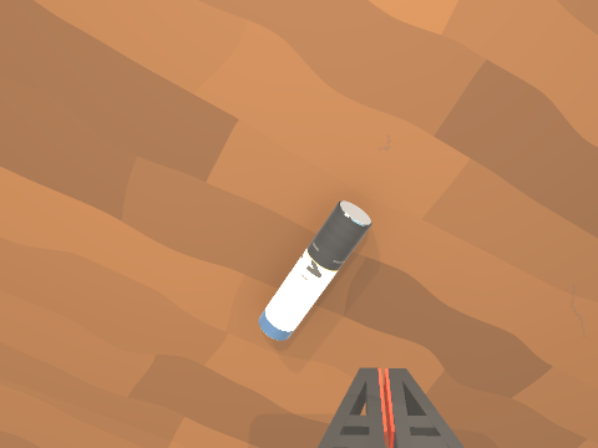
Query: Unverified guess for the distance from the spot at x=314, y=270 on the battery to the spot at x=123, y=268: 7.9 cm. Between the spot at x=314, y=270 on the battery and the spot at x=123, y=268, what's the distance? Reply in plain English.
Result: The straight-line distance between the spot at x=314, y=270 on the battery and the spot at x=123, y=268 is 5.7 cm.
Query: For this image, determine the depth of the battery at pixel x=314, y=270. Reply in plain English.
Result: The battery at pixel x=314, y=270 has a depth from the camera of 12.6 cm.
